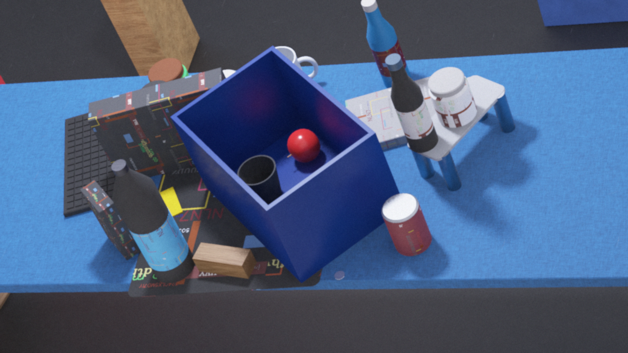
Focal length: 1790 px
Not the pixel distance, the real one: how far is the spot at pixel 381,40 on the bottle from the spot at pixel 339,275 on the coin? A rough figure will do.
0.5 metres
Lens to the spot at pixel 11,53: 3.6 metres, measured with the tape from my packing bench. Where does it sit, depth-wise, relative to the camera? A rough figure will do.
3.6 metres
